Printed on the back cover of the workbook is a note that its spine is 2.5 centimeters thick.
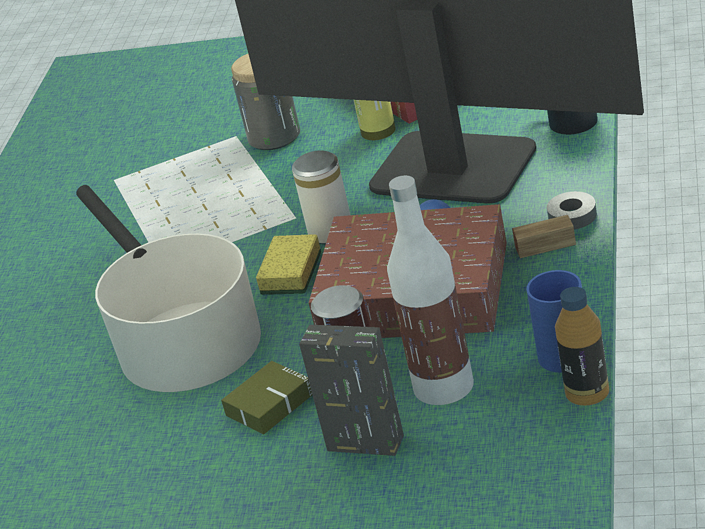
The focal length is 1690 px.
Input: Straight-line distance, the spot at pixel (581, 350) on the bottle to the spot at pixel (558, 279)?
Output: approximately 13 centimeters
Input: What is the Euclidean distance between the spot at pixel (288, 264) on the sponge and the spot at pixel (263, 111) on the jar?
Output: approximately 38 centimeters
